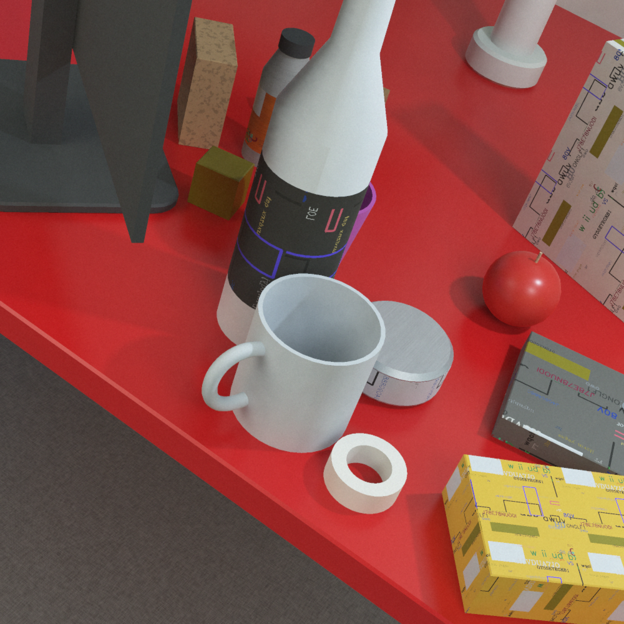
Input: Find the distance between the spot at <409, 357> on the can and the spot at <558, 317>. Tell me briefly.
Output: Roughly 8.2 in in a straight line.
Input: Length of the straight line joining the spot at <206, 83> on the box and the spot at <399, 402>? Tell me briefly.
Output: Roughly 13.5 in.
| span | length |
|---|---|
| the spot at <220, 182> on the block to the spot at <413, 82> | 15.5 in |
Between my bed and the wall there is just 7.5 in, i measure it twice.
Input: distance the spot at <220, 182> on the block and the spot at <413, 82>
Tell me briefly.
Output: Based on your figure, 15.5 in.
